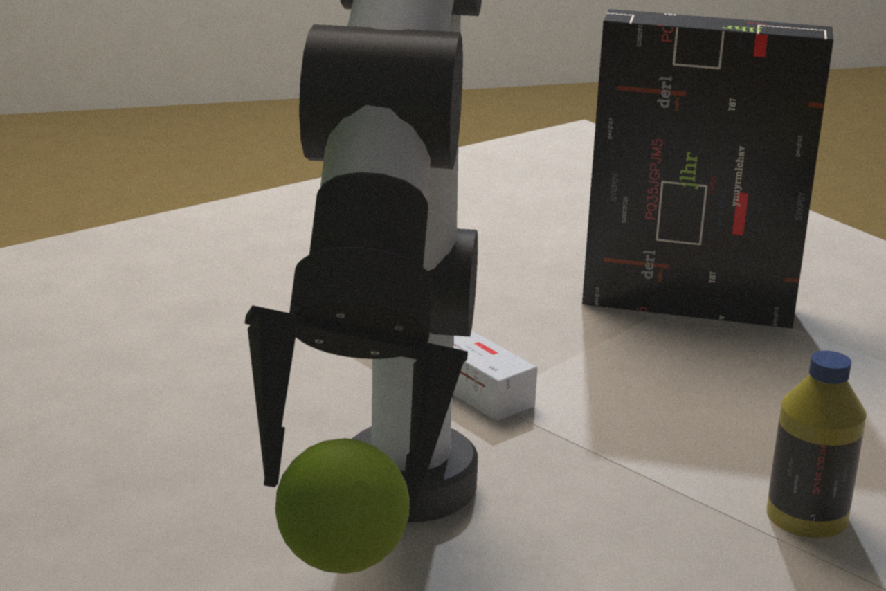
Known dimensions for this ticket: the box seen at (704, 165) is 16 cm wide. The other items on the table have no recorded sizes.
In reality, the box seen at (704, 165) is 16 cm wide.
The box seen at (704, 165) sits 110 cm from the camera.
